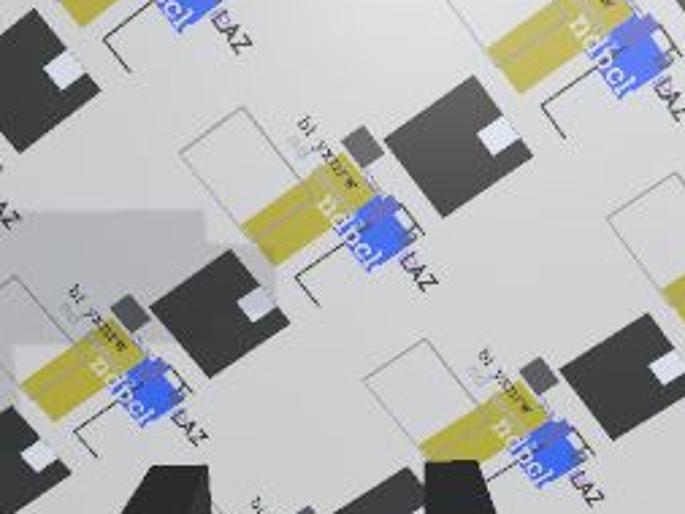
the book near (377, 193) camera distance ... 0.173 metres
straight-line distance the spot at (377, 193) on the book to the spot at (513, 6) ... 0.038 metres
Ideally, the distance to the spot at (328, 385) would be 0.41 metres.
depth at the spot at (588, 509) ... 0.19 metres
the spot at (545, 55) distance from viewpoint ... 0.163 metres
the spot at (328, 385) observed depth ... 0.186 metres
